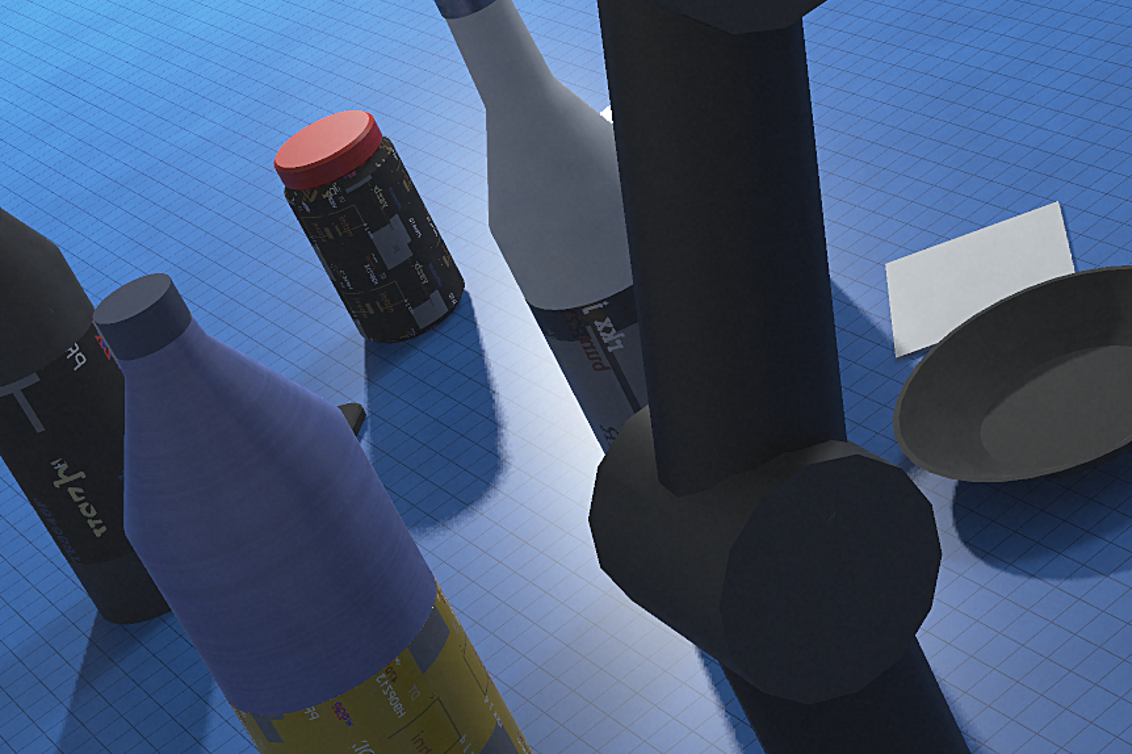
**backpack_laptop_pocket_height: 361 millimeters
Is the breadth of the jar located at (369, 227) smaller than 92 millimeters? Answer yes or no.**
Yes.

